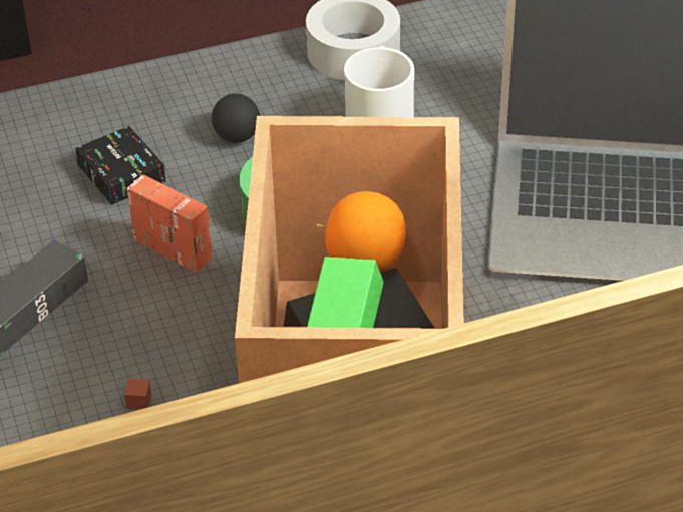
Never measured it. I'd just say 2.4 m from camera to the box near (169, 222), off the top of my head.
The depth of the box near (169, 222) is 1.9 m.
